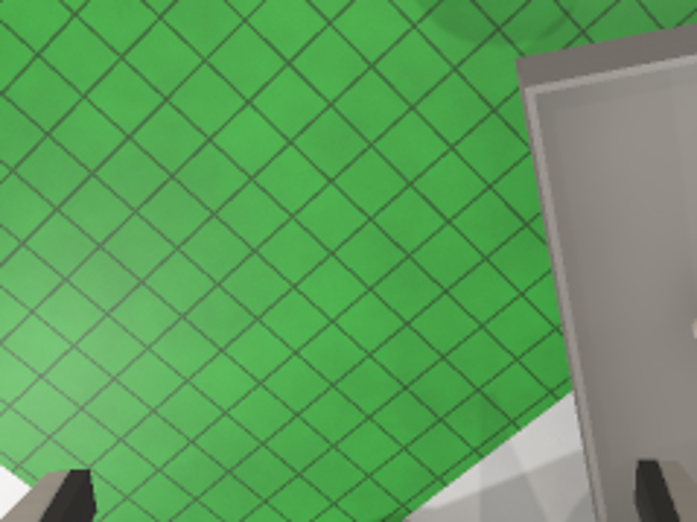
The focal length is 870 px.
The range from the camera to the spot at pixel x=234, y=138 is 38 centimetres.
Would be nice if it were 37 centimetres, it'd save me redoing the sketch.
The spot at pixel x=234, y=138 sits 38 centimetres from the camera.
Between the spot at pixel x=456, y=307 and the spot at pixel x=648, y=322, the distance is 9 centimetres.
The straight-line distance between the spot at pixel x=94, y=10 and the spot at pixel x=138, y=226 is 10 centimetres.
